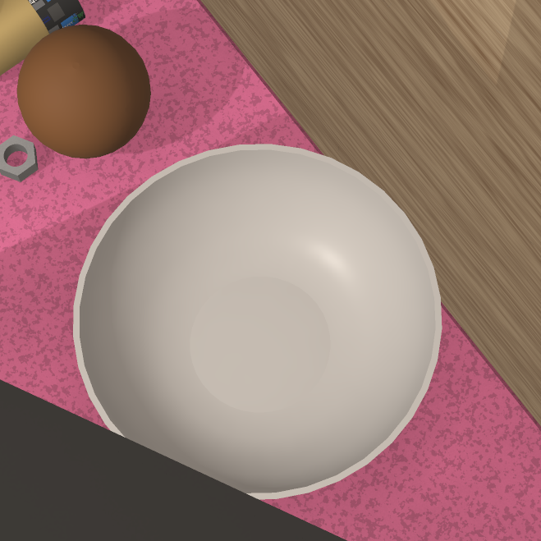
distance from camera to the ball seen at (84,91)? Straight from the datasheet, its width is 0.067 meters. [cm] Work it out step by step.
Real span = 6.7 cm (given)
Opposite edges: (21, 112), (146, 70)
Apparent span = sqrt((146 - 21)^2 + (112 - 70)^2) = 132 px
Focal length ≈ 1910 px
Depth = focal length * real span / apparent span = 1910 * 6.7 / 132 = 96.9 cm
